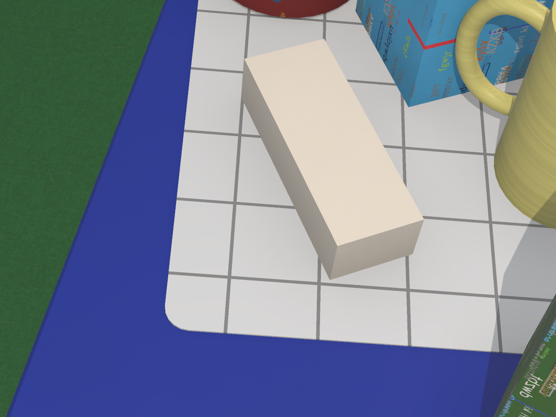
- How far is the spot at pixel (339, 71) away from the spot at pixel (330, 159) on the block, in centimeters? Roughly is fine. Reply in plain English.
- Approximately 5 centimetres.
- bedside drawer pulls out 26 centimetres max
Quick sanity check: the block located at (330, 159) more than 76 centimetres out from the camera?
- No.
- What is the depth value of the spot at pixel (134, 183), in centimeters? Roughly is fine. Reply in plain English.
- That's 52 centimetres.
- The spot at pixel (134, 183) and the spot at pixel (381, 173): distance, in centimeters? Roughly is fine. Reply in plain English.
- Roughly 12 centimetres in a straight line.
